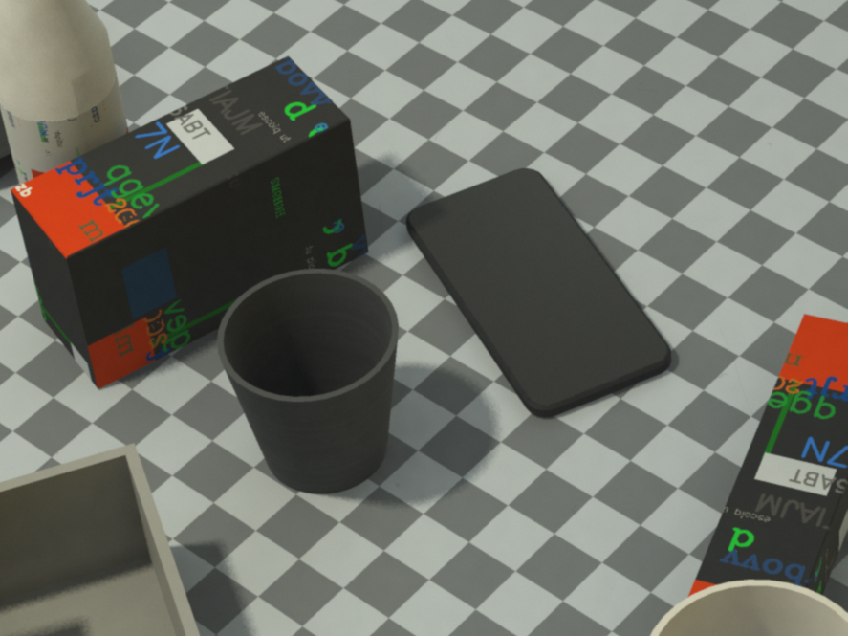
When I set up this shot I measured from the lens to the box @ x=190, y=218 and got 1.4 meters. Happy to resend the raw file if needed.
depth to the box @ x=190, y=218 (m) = 1.4
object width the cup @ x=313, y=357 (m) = 0.08
